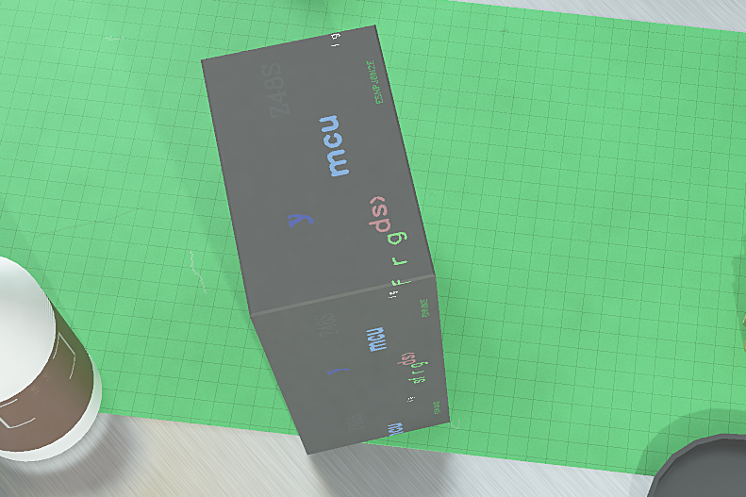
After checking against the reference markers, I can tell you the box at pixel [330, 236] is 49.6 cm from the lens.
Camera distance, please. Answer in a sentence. The distance from the camera to the box at pixel [330, 236] is 49.6 cm.
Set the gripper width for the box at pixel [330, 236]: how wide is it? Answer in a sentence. The physical width of the box at pixel [330, 236] comes out to 5.7 cm.
